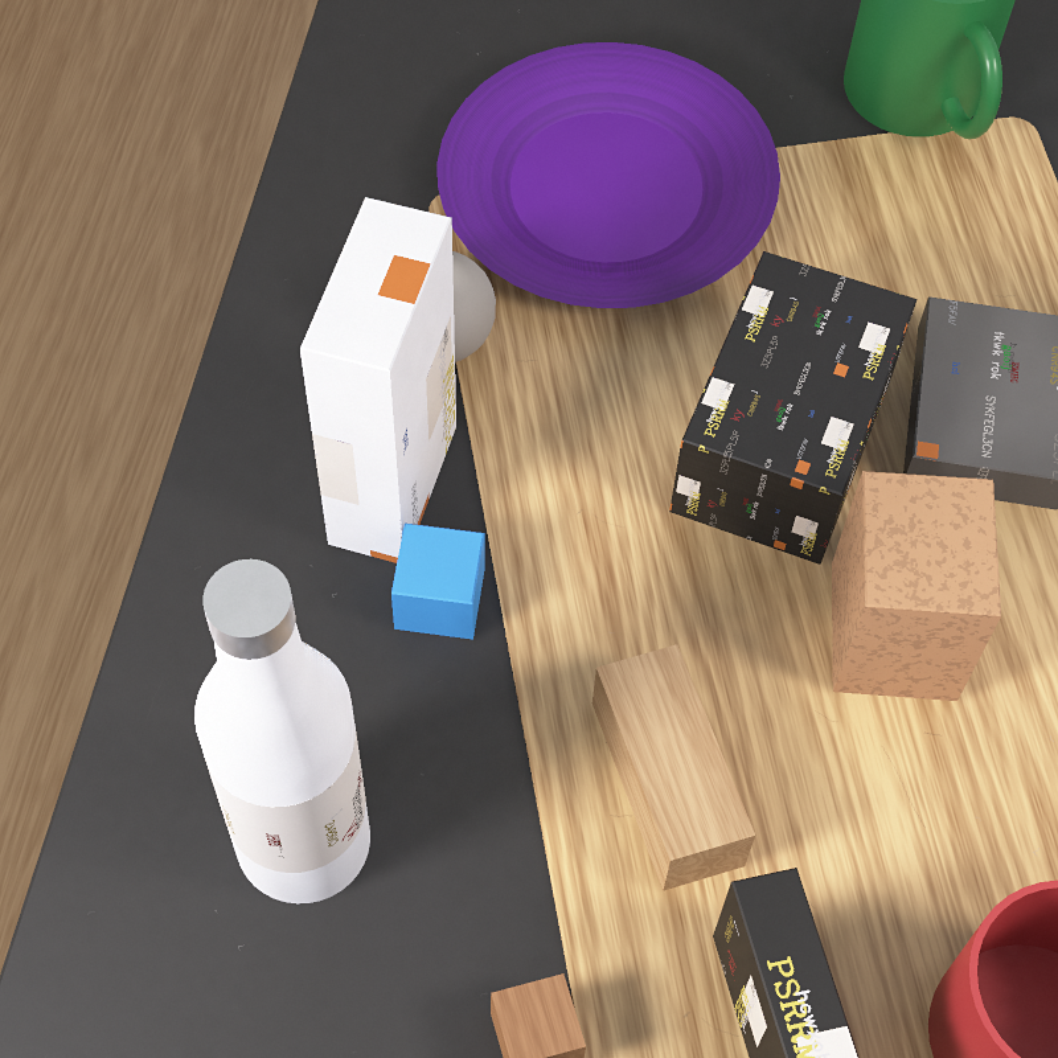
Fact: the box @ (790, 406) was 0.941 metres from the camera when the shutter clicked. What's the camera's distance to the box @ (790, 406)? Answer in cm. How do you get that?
Distance from the camera = 94.1 cm (your figure)
So the depth is 94.1 cm.
